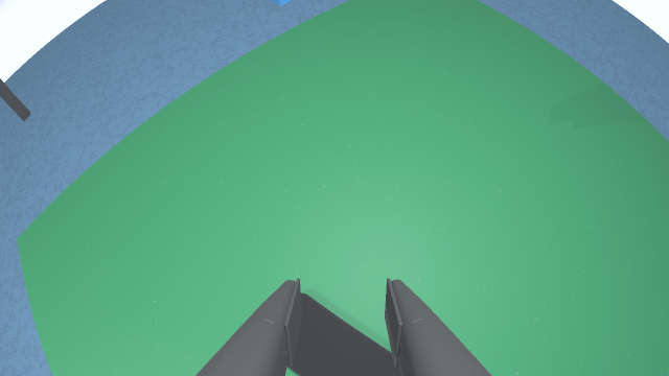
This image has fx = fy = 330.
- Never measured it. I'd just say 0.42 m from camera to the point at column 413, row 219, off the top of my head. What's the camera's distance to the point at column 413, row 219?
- Around 0.37 m.
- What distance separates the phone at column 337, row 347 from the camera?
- Around 0.3 m.
